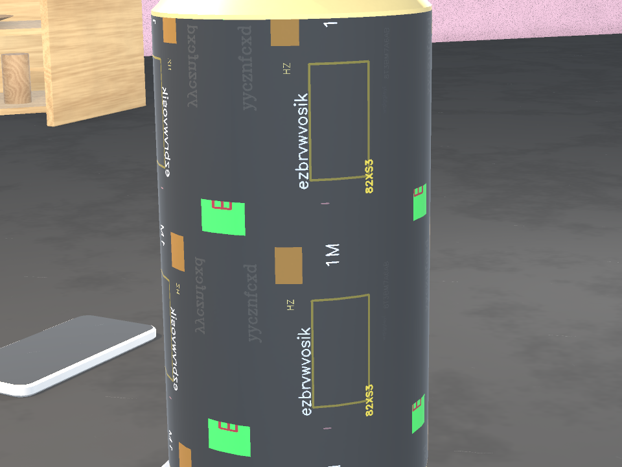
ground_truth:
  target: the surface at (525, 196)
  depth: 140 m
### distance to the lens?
Roughly 140.4 centimeters. The 140 m figure must have the wrong number or unit.

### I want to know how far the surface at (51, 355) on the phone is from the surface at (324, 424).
59.2 centimeters

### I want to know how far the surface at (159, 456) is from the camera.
69.8 centimeters

